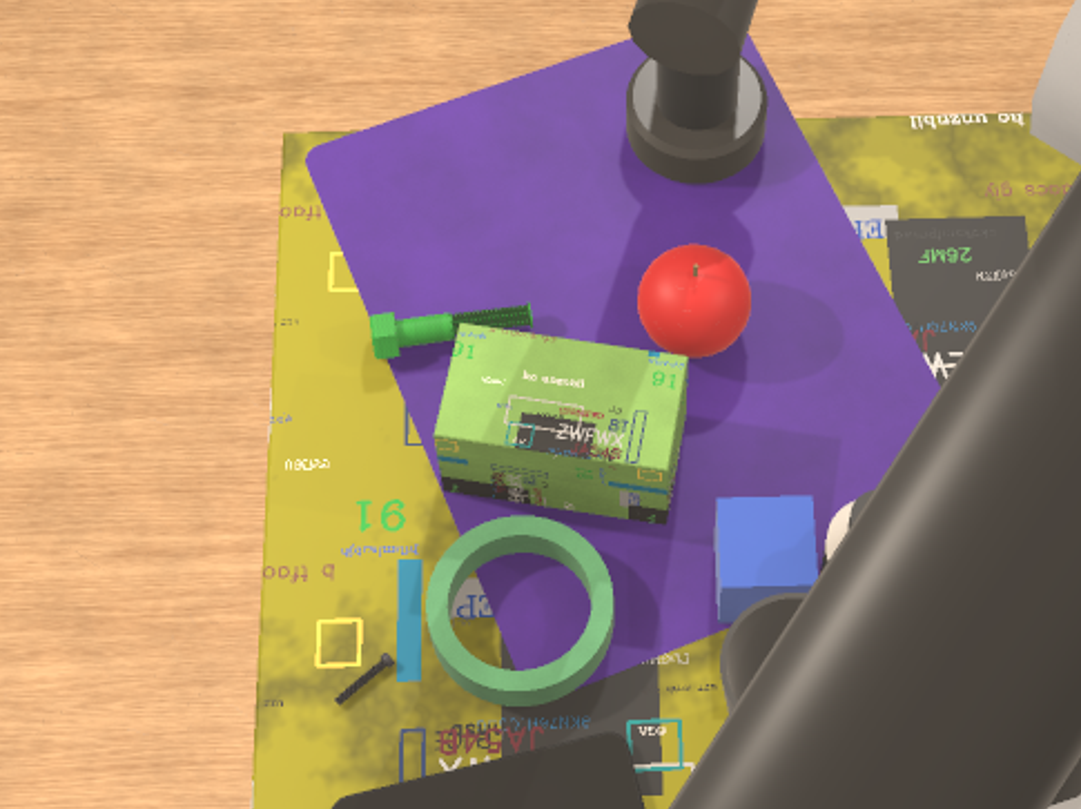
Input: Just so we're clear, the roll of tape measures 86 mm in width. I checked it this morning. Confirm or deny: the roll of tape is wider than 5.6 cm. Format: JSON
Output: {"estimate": true}
